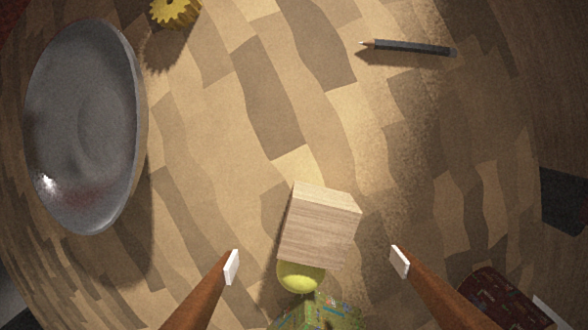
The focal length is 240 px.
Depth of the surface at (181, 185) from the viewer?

0.195 m

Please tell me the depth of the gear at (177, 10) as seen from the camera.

0.15 m

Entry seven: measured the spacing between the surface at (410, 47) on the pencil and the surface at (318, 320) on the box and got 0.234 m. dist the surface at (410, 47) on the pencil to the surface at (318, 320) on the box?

0.234 m

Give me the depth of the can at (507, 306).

0.135 m

